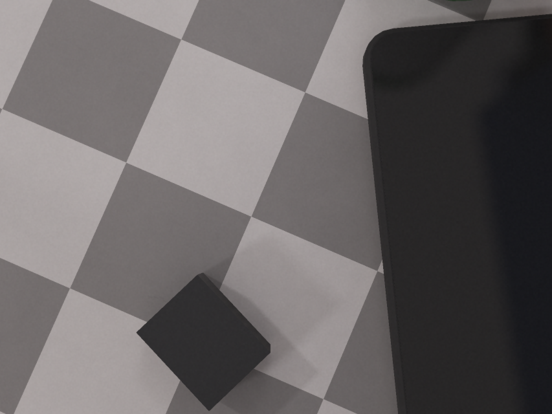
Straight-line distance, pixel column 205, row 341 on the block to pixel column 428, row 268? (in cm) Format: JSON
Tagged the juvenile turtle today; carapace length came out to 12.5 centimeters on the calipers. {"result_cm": 7.5}
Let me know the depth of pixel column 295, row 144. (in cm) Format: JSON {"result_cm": 23.1}
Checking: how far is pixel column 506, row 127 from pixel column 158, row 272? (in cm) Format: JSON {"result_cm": 12.4}
